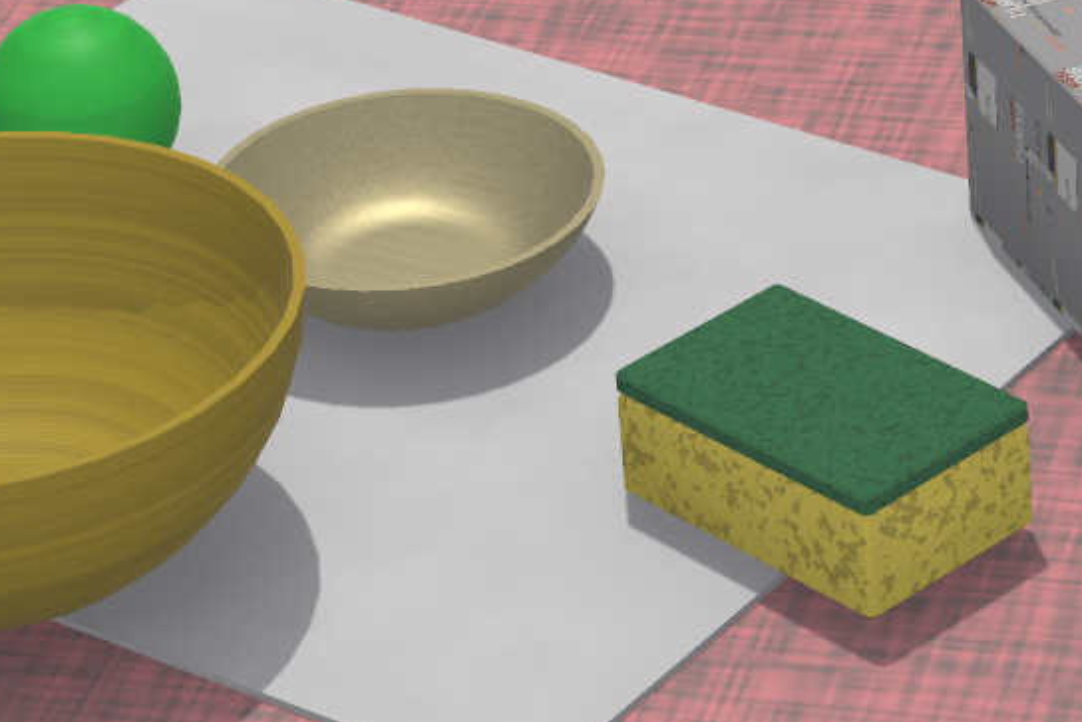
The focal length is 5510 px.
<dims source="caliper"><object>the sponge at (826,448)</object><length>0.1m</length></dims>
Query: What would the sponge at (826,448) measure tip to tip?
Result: 0.1m
